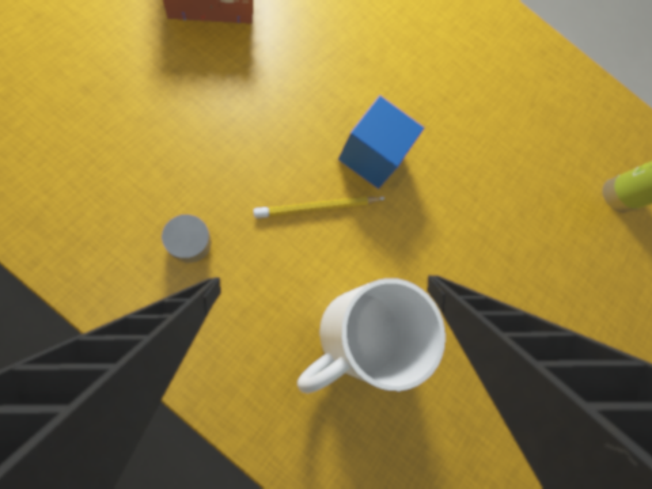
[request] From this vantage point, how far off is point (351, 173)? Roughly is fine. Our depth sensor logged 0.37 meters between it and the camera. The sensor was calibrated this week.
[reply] 0.37 meters
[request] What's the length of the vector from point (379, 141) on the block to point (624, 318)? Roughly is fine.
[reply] 0.33 meters
